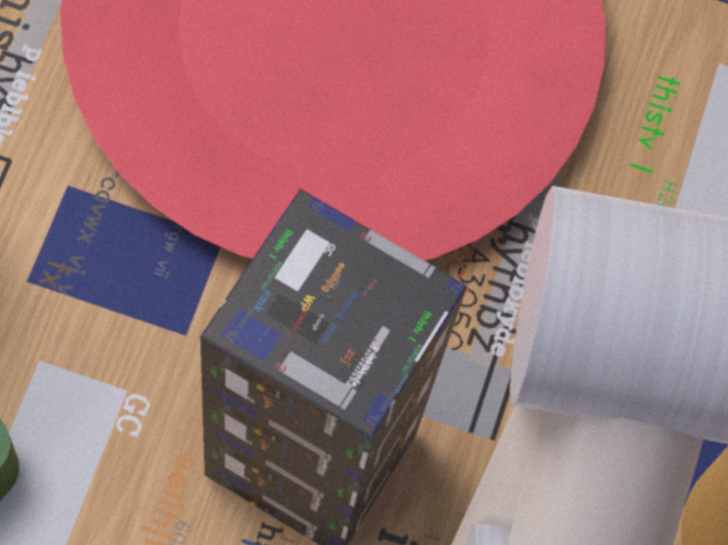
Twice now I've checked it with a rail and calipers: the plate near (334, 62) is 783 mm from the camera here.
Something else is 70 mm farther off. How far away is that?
853 mm
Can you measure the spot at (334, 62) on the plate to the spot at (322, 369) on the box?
239 mm
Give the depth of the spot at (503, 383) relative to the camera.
744 mm
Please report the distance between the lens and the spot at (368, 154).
770 mm
